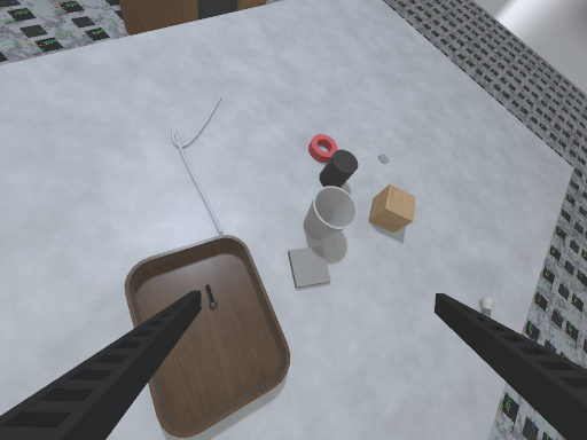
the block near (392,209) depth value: 46 cm
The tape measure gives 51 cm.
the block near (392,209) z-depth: 51 cm
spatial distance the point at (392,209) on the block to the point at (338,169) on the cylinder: 12.9 cm
